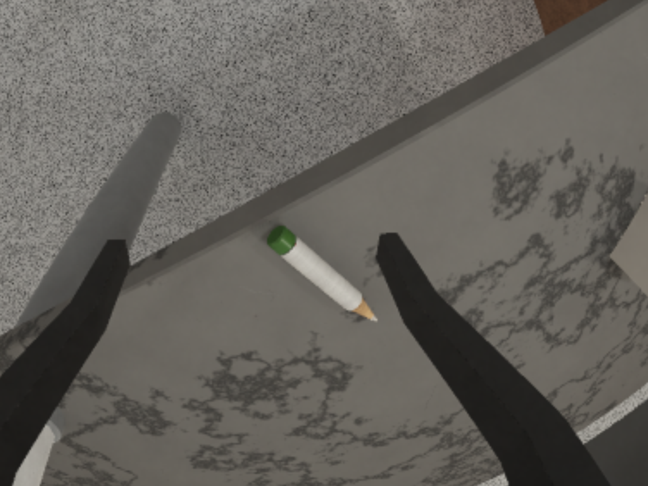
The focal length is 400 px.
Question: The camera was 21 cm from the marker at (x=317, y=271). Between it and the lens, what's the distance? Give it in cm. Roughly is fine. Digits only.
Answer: 21

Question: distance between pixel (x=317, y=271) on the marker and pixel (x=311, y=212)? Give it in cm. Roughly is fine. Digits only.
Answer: 3

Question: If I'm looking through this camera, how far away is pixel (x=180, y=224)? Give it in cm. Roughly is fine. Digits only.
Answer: 109

